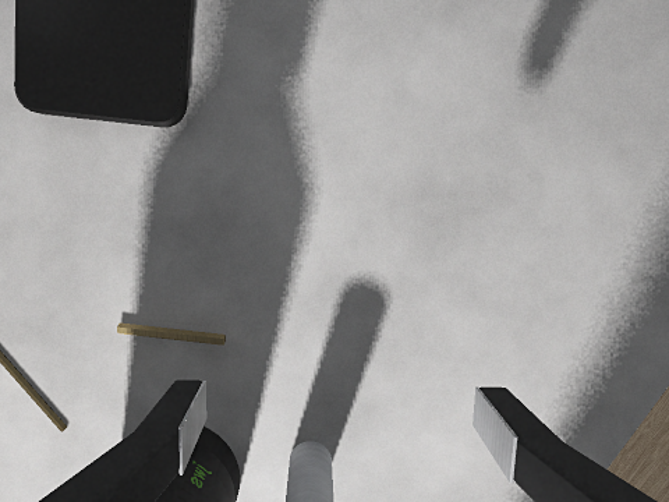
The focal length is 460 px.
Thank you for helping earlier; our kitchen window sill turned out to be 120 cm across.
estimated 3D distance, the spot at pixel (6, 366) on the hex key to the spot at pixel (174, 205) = 12 cm
